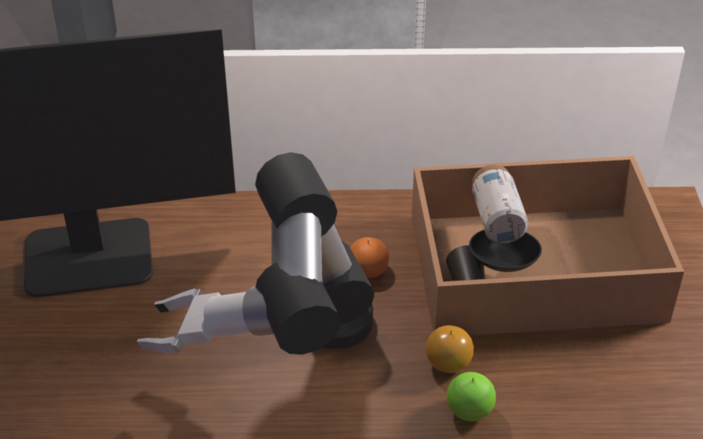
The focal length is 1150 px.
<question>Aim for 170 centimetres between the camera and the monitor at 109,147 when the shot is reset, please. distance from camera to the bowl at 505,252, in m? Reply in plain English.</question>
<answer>1.97 meters from the camera.</answer>
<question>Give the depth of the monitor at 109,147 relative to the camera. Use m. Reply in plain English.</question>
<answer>About 1.88 meters.</answer>
